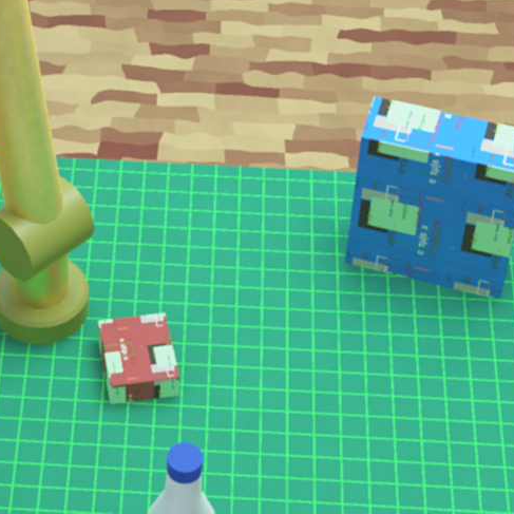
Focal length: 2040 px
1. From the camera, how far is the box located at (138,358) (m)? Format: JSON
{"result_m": 2.03}
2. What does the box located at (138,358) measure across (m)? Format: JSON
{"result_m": 0.07}
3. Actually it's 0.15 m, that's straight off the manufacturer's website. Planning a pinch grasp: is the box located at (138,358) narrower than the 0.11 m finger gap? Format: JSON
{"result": false}
